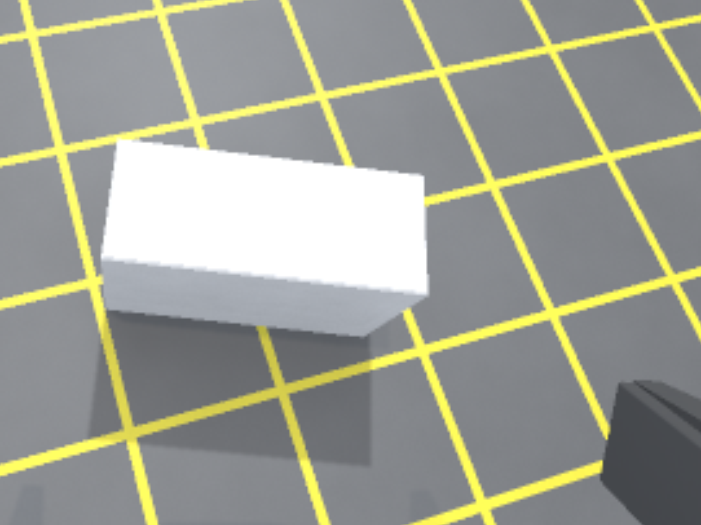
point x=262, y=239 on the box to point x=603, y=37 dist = 20.1 centimeters
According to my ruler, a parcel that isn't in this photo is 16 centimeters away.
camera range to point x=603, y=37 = 31.3 centimeters
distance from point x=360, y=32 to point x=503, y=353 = 13.2 centimeters
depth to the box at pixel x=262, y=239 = 18 centimeters
